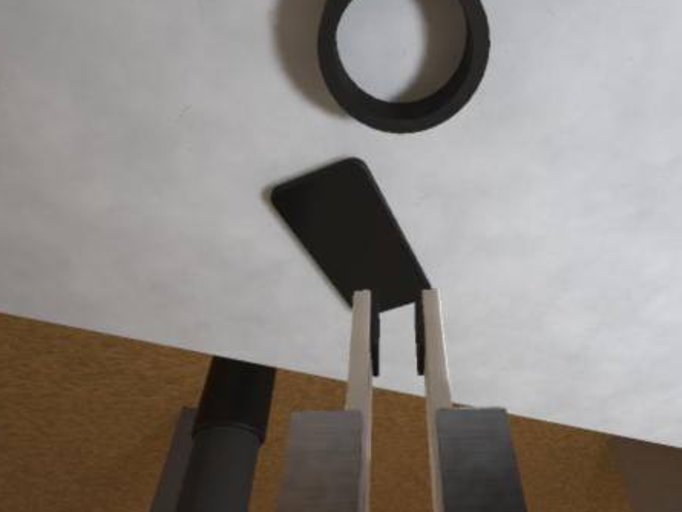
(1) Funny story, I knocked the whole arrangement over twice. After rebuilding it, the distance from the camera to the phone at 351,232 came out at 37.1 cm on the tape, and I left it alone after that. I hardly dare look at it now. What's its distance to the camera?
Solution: From what you told me, 37.1 cm.
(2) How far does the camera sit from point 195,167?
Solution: 34.7 cm from the camera.
